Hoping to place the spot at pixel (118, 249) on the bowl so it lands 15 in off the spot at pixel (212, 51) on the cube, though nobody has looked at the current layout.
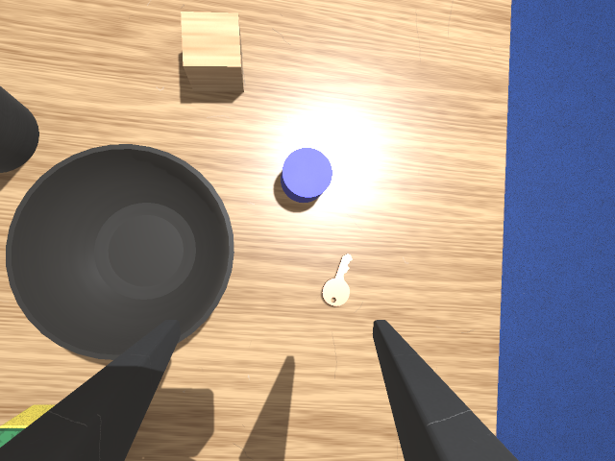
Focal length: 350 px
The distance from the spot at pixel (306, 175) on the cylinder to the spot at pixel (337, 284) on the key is 3.3 in.
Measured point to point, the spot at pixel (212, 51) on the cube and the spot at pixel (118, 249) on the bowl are 5.8 in apart.
